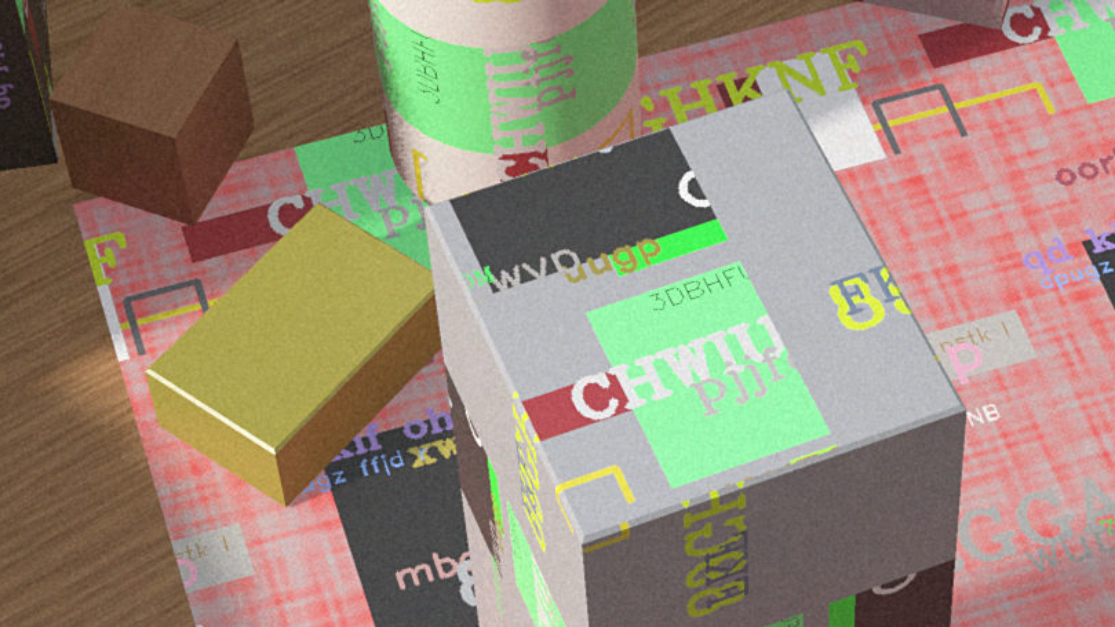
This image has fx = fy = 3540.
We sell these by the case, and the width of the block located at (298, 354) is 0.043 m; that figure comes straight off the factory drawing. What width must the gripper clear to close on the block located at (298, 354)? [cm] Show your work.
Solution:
True span: about 4.3 cm (given)
Answer: 4.3 cm
